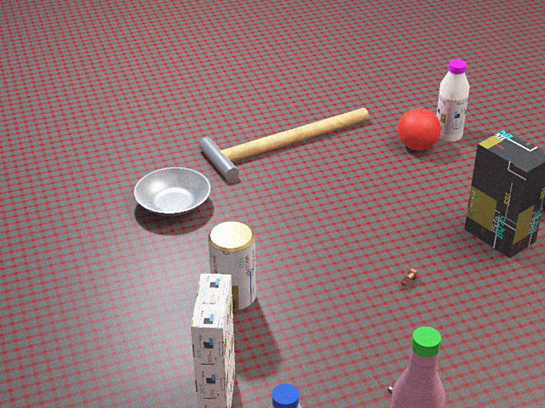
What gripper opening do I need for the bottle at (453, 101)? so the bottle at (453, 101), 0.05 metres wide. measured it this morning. That's given as 0.05 metres.
